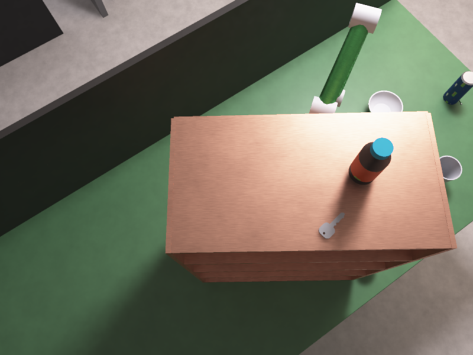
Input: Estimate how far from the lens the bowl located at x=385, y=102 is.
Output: 55 in
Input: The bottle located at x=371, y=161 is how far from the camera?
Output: 22.9 in
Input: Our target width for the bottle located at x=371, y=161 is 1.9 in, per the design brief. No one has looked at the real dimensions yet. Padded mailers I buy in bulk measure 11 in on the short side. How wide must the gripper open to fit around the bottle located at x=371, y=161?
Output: 1.8 in
